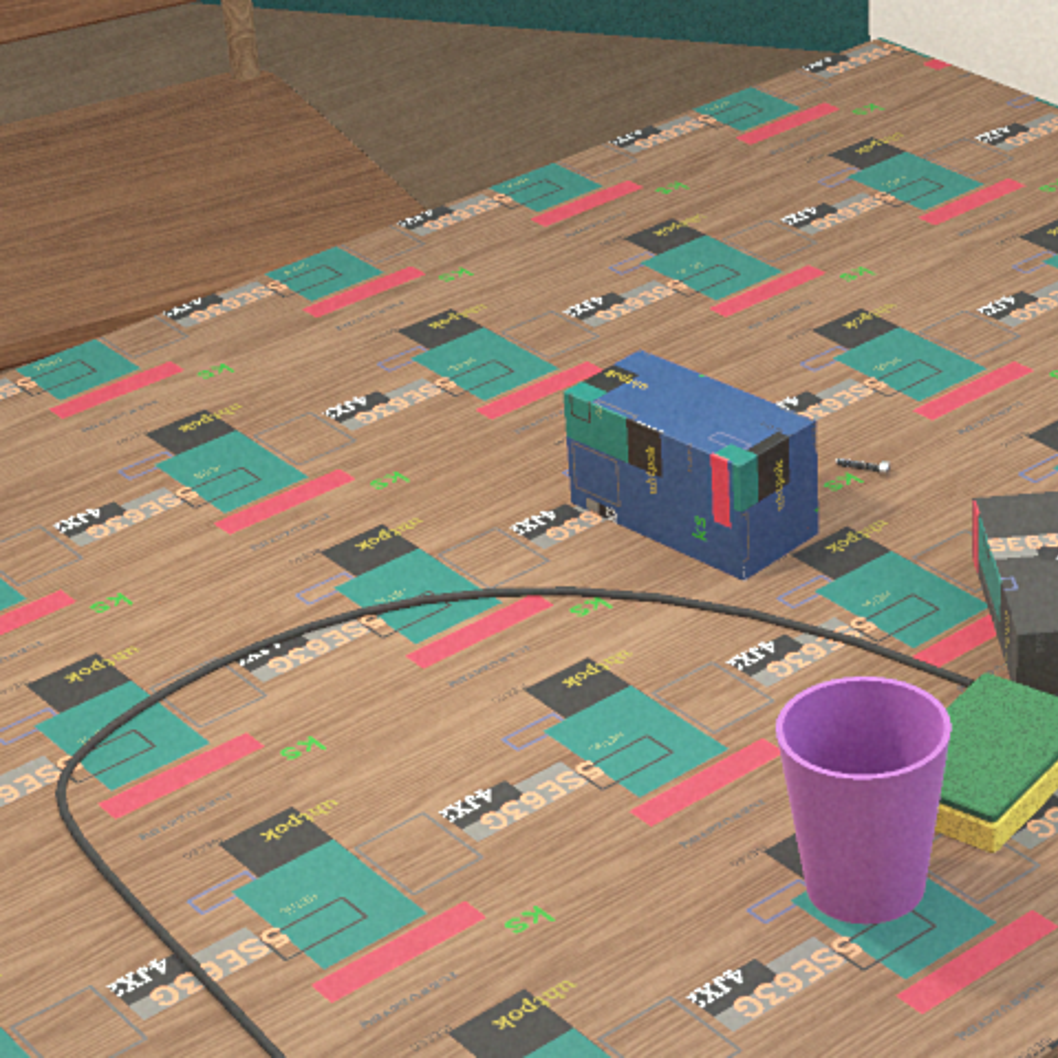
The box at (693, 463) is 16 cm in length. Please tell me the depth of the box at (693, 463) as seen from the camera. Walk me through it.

Physical size = 16.0 cm, as given
Edges: (564, 412), (817, 516)
Apparent size = √((817 − 564)² + (516 − 412)²) = 274 px
Focal length ≈ 2920 px
Distance from the camera = focal length × physical size ÷ apparent size = 2920 × 16.0 ÷ 274 = 170.5 cm
